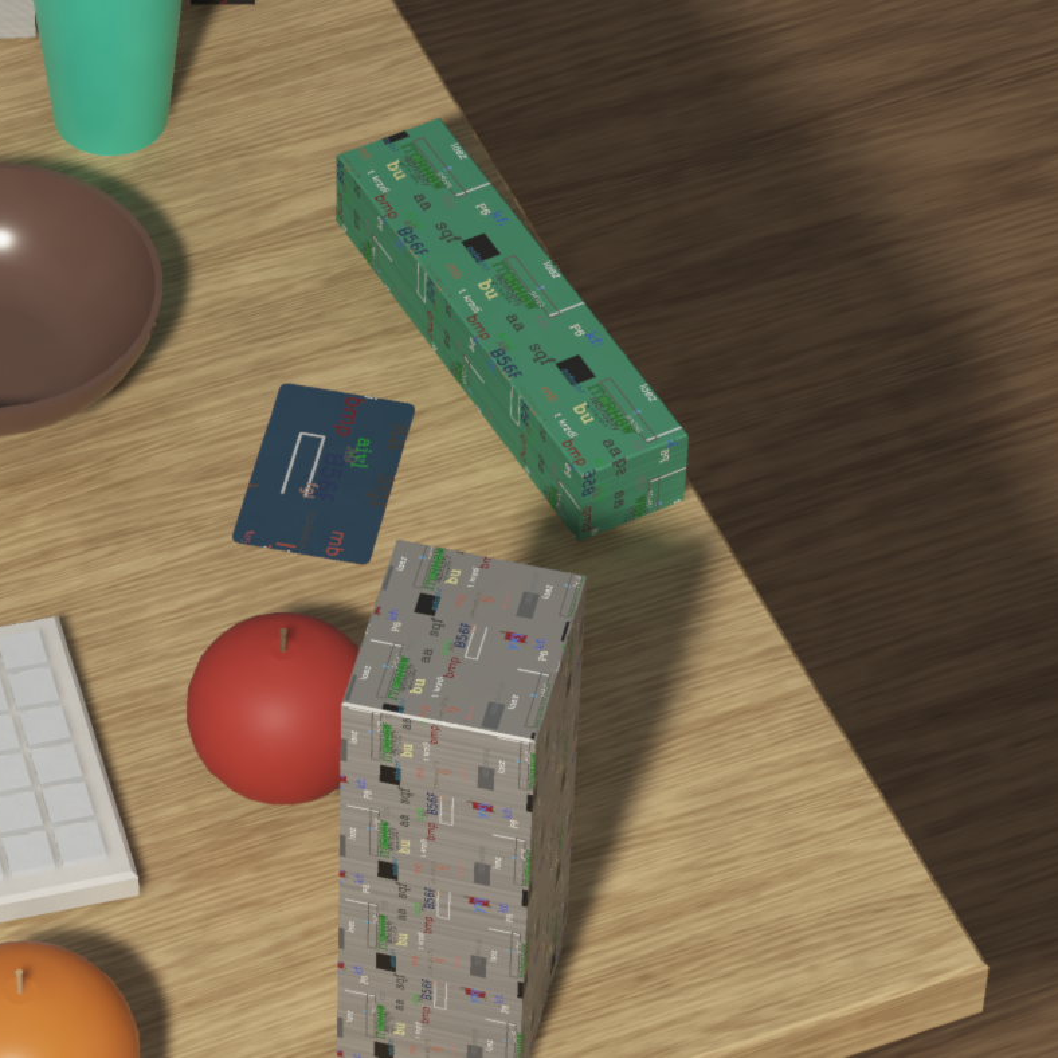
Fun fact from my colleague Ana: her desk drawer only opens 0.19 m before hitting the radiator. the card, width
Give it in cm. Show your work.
Depth ≈ 228.8 cm
Endpoints: (259, 454), (389, 492)
Size in the image = √((389 − 259)² + (492 − 454)²) = 135 px
Focal length ≈ 5940 px
Physical size = depth × size in the image ÷ focal length = 228.8 × 135 ÷ 5940 = 5.2 cm
